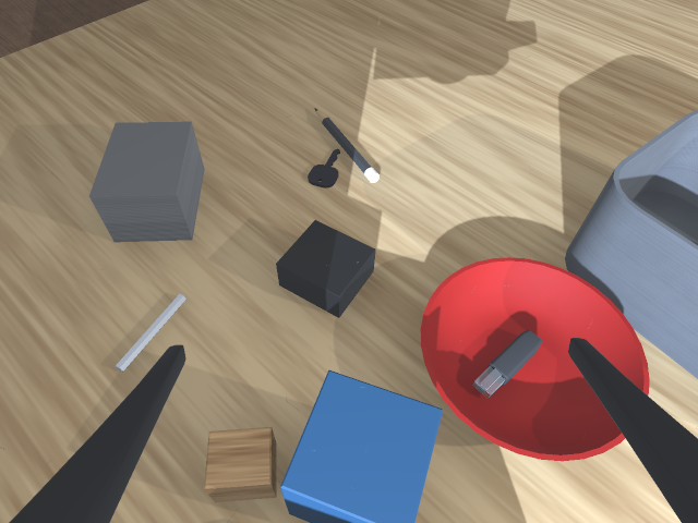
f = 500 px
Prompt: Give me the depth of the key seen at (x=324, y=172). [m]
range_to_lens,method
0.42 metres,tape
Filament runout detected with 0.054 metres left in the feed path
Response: 0.42

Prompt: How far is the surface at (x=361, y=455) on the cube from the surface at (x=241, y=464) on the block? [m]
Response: 0.065

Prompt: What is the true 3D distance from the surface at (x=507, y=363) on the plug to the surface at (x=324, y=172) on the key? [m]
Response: 0.214

